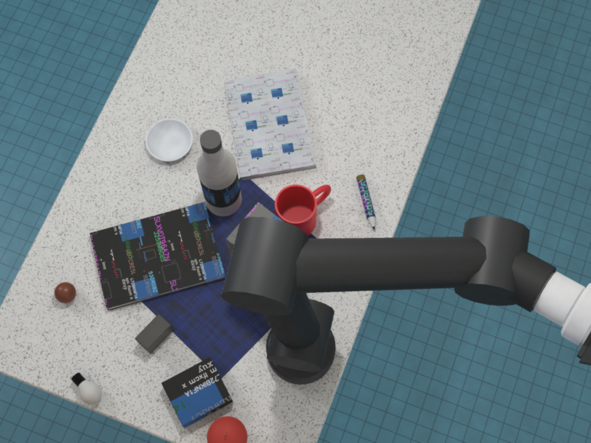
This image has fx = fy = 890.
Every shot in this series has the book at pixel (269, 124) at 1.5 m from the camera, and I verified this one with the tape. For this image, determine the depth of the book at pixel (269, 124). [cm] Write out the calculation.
Depth ~ 150.0 cm, as given
There's nothing to calculate: the depth is 150.0 cm.
